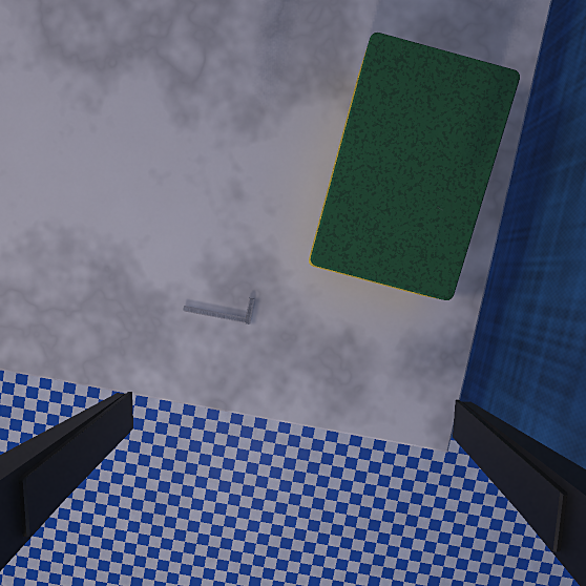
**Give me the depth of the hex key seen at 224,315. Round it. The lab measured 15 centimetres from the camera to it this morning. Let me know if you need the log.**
15 centimetres

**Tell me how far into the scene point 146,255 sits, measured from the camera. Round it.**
15 centimetres

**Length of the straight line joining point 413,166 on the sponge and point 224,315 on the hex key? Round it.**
10 centimetres

